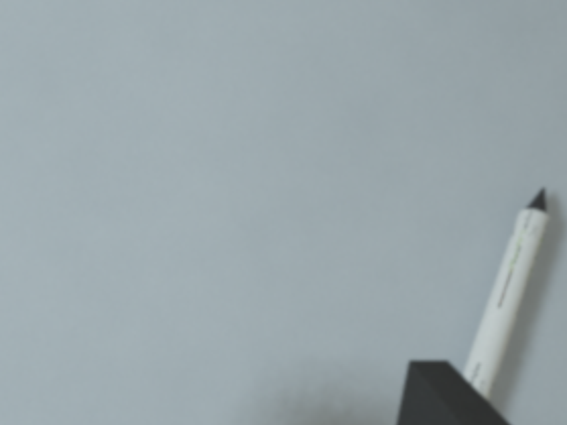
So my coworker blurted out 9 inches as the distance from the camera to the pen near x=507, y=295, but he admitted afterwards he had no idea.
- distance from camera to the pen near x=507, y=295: 7 inches.
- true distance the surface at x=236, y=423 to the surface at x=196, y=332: 1 inch.
